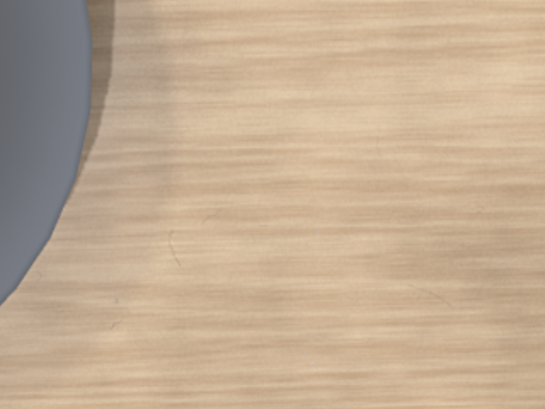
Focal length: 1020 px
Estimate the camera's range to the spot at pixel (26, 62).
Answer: about 0.284 metres
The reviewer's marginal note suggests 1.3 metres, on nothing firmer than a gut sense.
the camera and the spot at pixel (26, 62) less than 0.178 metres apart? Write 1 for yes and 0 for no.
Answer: 0
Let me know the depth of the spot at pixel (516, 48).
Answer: about 0.319 metres
